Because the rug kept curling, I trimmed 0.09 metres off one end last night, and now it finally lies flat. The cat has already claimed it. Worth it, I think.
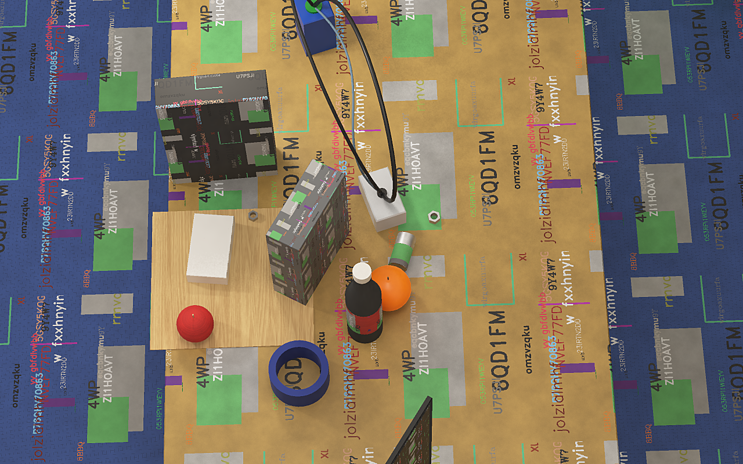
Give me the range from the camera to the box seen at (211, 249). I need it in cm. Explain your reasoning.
True size ≈ 12.3 cm
Edges: (206, 283), (214, 215)
Apparent size = sqrt((214 - 206)^2 + (283 - 215)^2) = 68 px
Focal length ≈ 2080 px
Depth = focal length * true size / apparent size = 2080 * 12.3 / 68 = 376.2 cm
